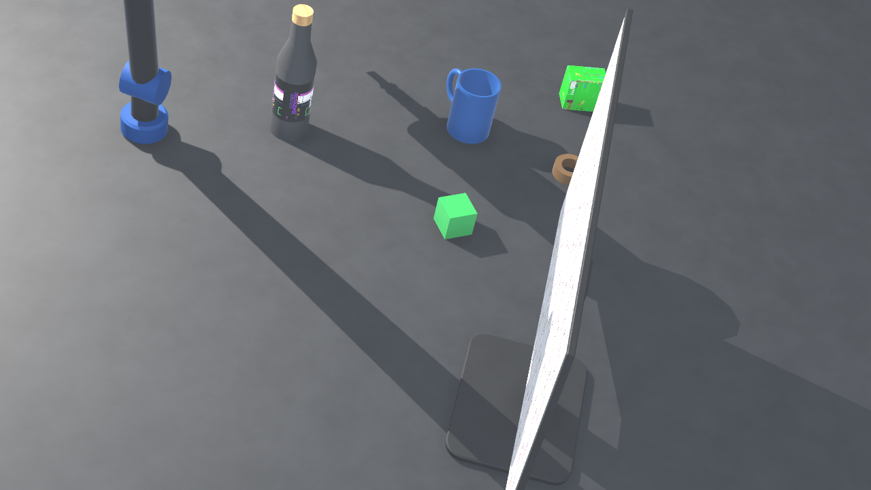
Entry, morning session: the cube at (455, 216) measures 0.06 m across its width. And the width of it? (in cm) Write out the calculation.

True span = 6.0 cm (your figure)
Answer: 6.0 cm
